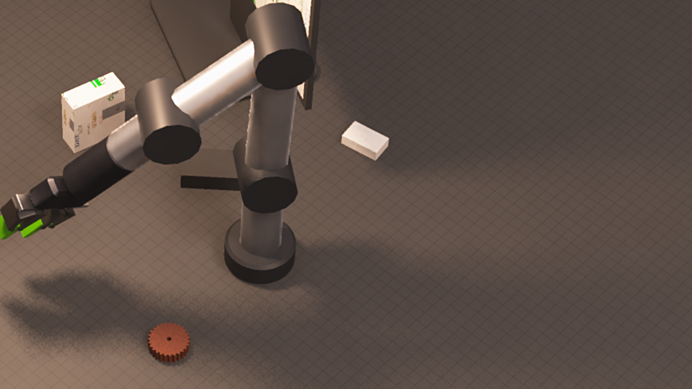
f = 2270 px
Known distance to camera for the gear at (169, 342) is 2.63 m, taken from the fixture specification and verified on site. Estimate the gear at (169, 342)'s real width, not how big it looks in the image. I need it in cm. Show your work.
Depth ≈ 263.0 cm (given)
Edge pixels: (148, 342), (189, 342)
Size in pixels = 189 - 148 = 41 px
Real size = depth × size in pixels / focal length = 263.0 × 41 / 2270 = 4.8 cm
